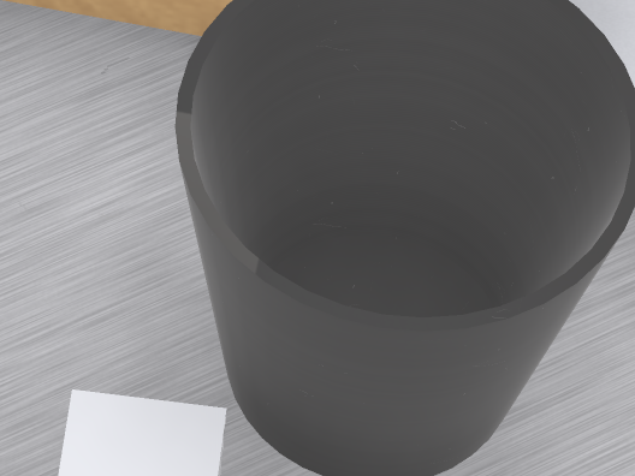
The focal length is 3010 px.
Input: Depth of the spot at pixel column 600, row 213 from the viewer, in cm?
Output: About 60.1 cm from the camera.
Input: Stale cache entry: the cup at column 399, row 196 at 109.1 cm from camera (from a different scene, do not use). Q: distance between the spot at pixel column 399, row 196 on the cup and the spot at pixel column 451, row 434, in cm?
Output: Straight line: 6.5 cm.
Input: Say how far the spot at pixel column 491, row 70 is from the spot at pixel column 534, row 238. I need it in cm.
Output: Estimated: 3.9 cm.
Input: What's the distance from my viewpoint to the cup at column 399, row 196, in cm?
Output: Maybe 66.4 cm.
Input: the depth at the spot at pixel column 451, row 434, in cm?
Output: Somewhere near 62.2 cm.
